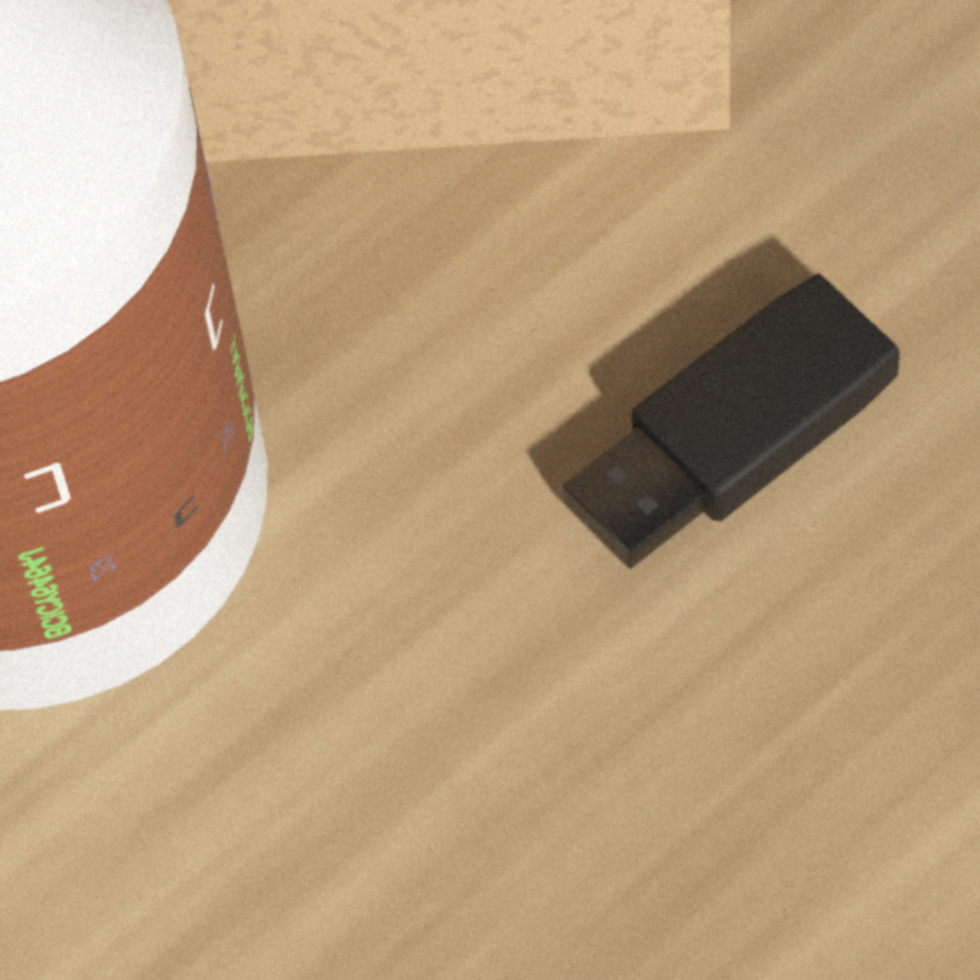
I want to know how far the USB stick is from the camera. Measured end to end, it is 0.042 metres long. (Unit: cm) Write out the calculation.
True size ~ 4.2 cm, as given
Edge pixels: (591, 531), (865, 316)
Size in pixels = sqrt((865 - 591)**2 + (531 - 316)**2) = 348 px
Focal length ~ 3800 px
Depth = focal length * true size / size in pixels = 3800 * 4.2 / 348 = 45.9 cm
